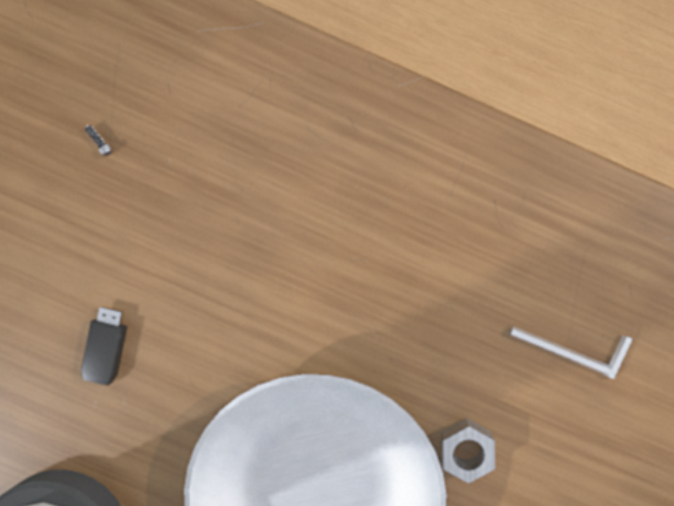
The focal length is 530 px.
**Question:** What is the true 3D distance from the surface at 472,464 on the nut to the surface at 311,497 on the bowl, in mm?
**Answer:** approx 109 mm

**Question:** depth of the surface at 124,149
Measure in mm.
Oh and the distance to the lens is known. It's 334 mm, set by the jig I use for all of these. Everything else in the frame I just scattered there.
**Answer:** That's given as 334 mm.

